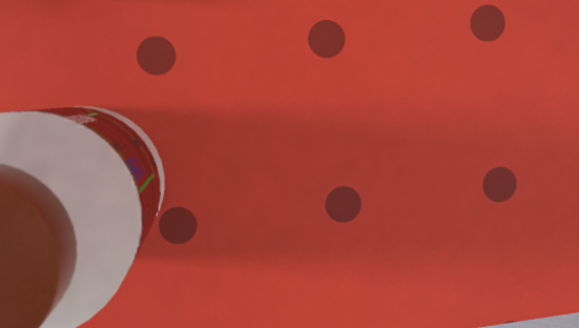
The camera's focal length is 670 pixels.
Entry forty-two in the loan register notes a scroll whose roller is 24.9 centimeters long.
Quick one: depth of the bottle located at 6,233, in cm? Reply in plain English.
10.1 cm.
